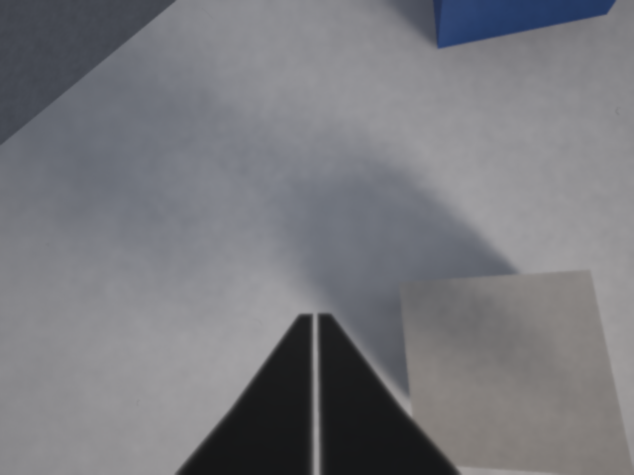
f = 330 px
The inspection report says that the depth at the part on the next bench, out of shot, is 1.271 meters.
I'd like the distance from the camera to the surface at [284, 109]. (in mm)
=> roughly 147 millimetres
